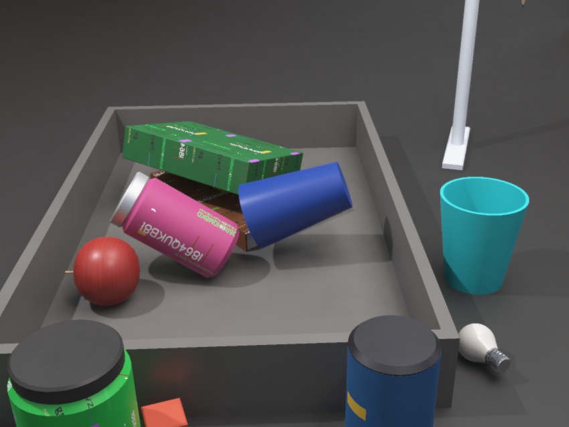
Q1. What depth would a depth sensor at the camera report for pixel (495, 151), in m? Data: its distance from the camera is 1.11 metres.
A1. It's 1.11m.

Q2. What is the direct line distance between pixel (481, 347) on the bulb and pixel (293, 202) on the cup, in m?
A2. It comes to 0.253m.

